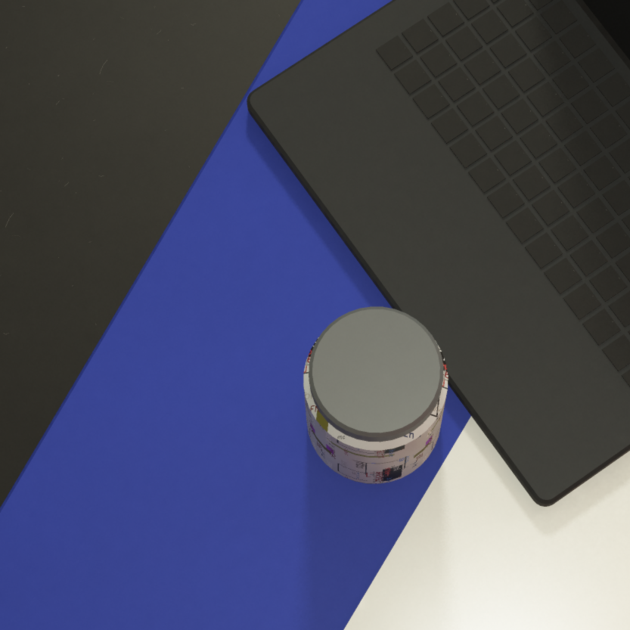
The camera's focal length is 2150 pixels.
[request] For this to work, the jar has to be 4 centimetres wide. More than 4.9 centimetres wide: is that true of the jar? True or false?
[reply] true
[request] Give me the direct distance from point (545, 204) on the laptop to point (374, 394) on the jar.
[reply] 20.1 centimetres
